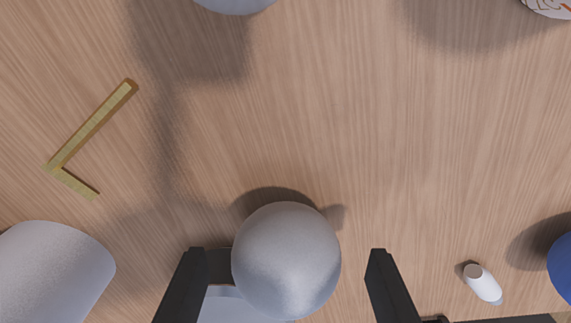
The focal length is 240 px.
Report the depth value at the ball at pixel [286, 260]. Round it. About 4 inches
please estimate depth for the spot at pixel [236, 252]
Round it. About 4 inches
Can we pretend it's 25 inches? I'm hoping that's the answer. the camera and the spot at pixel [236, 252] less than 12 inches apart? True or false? True
